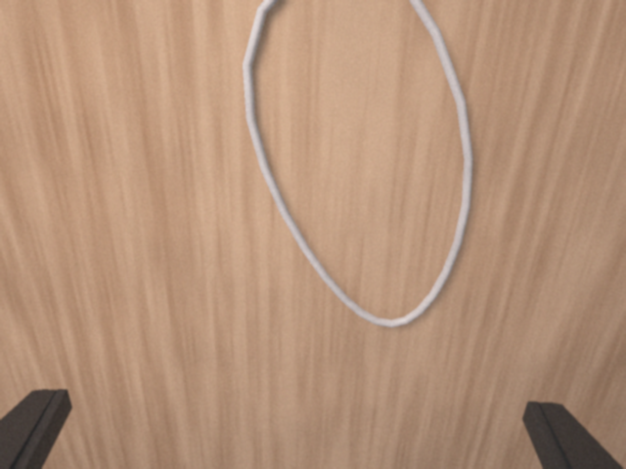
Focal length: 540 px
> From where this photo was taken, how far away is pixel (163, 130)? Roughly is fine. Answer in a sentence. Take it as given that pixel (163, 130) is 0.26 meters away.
The distance between the lens and pixel (163, 130) is 0.26 meters.
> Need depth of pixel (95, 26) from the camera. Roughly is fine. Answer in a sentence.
Pixel (95, 26) has a depth from the camera of 0.24 meters.
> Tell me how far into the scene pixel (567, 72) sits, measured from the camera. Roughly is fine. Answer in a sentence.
Pixel (567, 72) is at a depth of 0.25 meters.
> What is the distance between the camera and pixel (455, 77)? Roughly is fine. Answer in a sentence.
Pixel (455, 77) has a depth from the camera of 0.24 meters.
